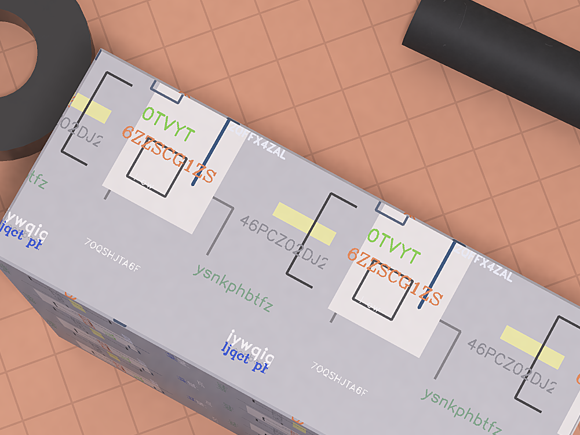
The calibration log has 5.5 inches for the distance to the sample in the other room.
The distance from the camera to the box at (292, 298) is 24.8 inches.
